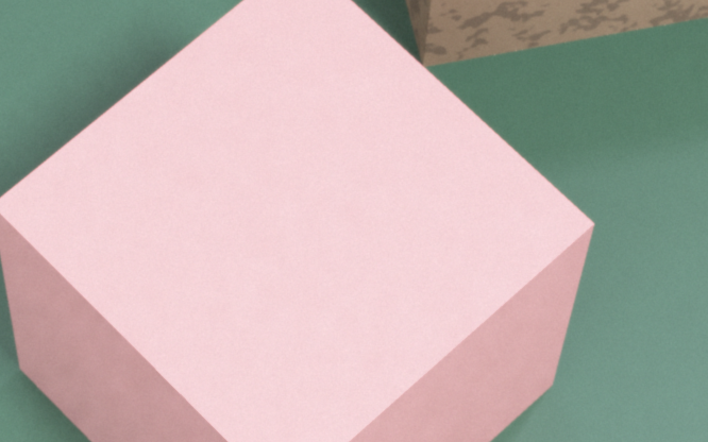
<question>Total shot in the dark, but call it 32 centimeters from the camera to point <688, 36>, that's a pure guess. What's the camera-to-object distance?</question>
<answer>~41.3 centimeters</answer>
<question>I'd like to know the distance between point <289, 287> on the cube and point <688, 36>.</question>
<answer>~9.8 centimeters</answer>
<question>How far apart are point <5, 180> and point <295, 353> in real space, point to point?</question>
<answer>~7.9 centimeters</answer>
